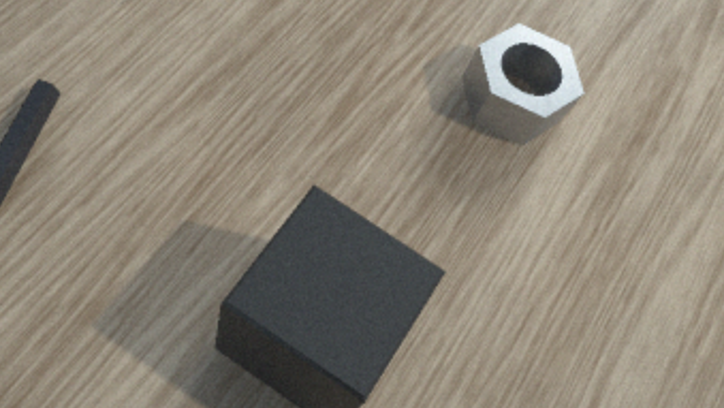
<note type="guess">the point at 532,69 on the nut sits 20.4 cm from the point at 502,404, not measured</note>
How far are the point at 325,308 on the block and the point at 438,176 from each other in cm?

8.4 cm

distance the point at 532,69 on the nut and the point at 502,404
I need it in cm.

11.5 cm

